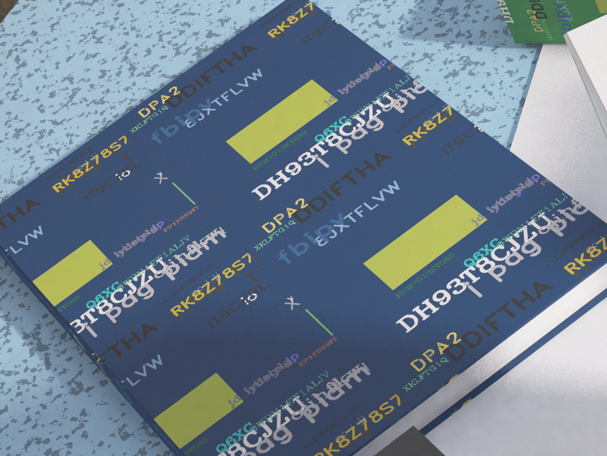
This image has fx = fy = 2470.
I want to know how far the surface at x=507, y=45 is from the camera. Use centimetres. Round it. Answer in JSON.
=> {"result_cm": 82}
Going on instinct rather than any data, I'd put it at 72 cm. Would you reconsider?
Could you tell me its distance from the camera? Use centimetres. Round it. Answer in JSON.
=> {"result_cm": 82}
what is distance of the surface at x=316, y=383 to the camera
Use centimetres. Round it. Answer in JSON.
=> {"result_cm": 72}
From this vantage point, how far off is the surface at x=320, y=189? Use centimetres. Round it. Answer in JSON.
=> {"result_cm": 78}
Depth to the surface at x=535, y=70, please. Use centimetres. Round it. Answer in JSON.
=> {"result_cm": 80}
